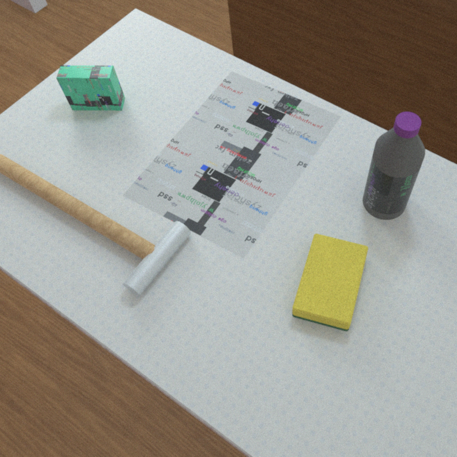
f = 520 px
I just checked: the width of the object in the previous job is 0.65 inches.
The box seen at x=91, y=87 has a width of 4 inches.
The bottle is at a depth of 25 inches.
